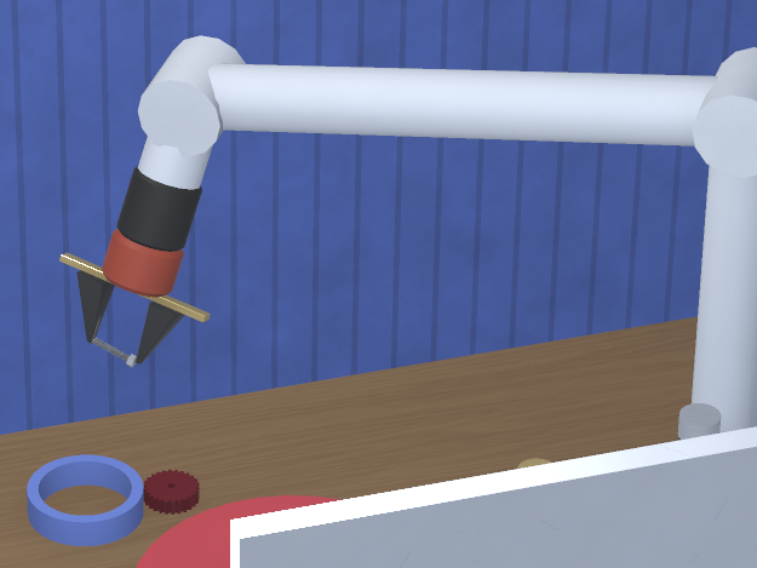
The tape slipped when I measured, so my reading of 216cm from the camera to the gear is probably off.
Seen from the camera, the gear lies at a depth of 344cm.
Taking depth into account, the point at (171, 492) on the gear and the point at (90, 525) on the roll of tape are 9cm apart.
